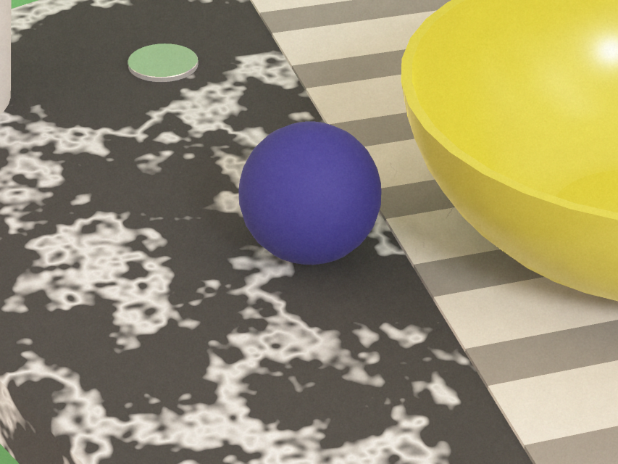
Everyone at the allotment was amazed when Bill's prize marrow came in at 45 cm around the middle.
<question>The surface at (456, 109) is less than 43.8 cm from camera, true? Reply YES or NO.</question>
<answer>NO</answer>
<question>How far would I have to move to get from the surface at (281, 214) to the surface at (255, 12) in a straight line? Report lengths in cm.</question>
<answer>16.8 cm</answer>
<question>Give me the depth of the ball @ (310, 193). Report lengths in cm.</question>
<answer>47.3 cm</answer>
